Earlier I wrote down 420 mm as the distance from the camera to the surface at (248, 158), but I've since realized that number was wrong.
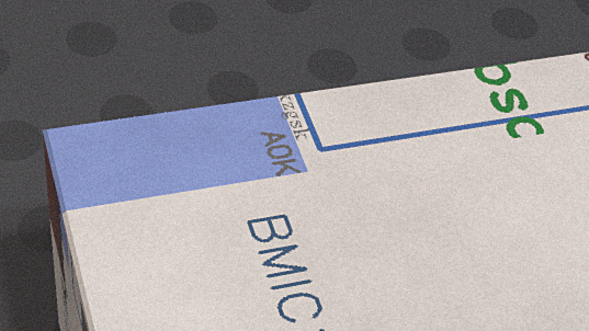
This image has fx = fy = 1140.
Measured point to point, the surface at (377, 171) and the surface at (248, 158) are 25 mm apart.
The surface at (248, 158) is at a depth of 214 mm.
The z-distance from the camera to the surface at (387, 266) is 200 mm.
